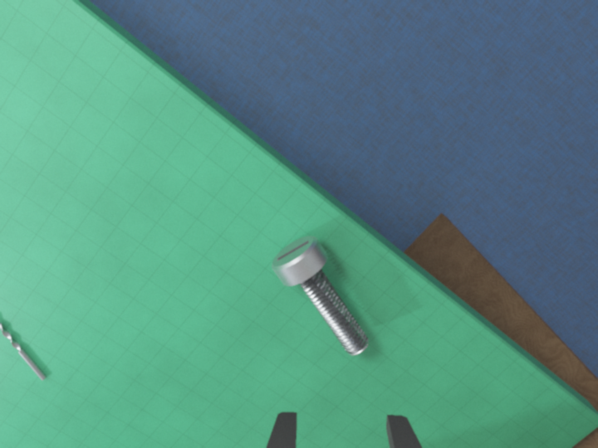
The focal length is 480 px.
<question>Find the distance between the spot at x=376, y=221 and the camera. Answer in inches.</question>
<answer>around 43.8 inches</answer>
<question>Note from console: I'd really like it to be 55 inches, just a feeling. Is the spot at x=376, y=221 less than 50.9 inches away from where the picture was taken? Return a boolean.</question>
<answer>true</answer>
